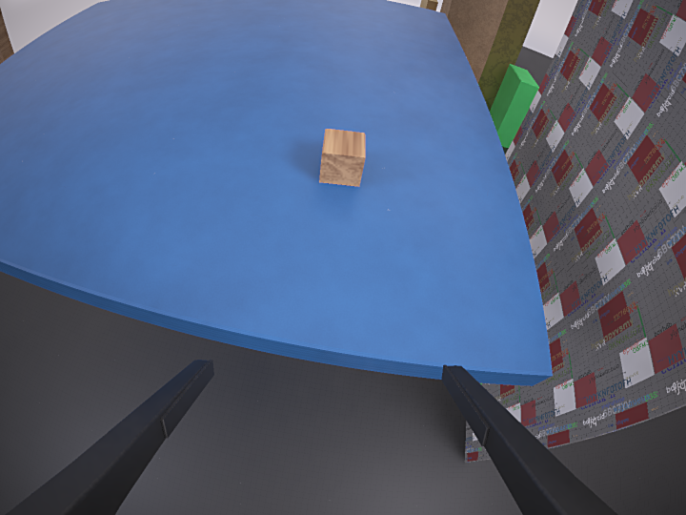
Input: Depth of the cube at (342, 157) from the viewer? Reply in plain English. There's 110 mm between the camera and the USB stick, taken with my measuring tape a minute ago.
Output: 251 mm, roughly.
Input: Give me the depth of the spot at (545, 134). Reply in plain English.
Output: It's roughly 792 mm from the lens.
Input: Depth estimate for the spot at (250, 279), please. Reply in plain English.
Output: Looks like 216 mm.
